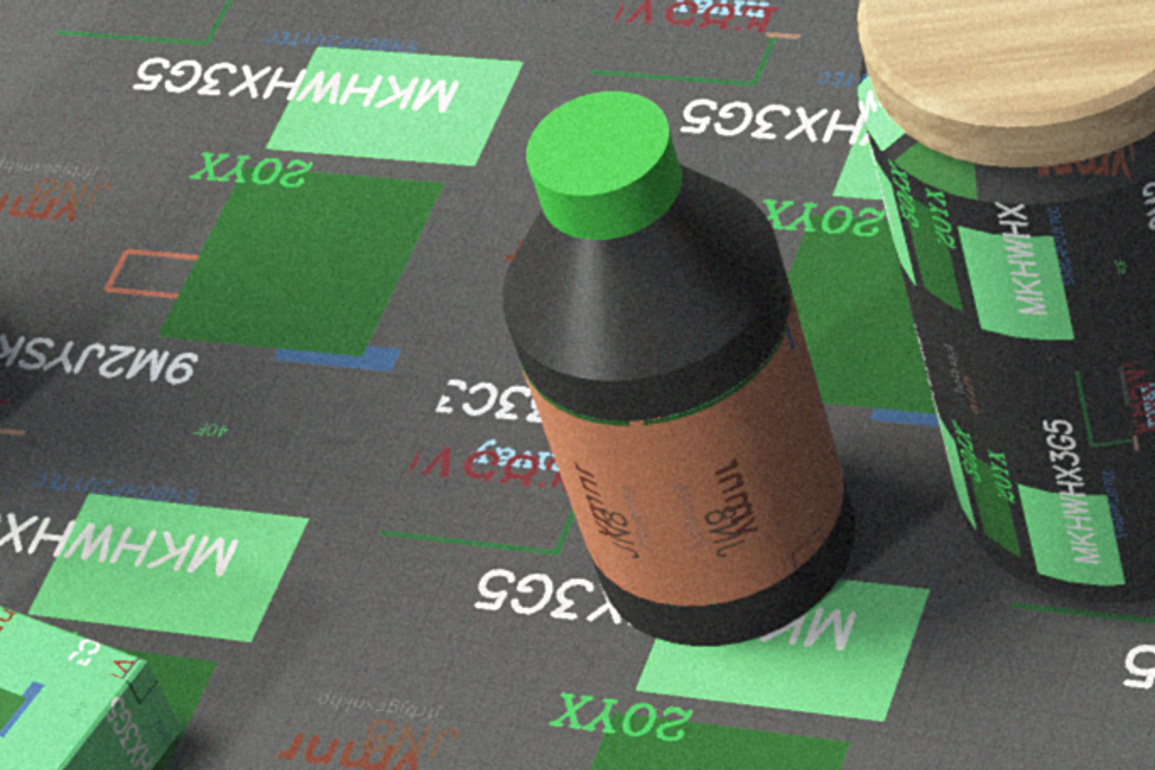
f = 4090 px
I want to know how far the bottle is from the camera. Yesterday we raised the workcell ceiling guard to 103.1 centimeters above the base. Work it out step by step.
True size ≈ 5.9 cm
Edges: (537, 411), (799, 324)
Apparent size = √((799 − 537)² + (411 − 324)²) = 276 px
Distance = focal length × true size / apparent size = 4090 × 5.9 / 276 = 87.4 cm
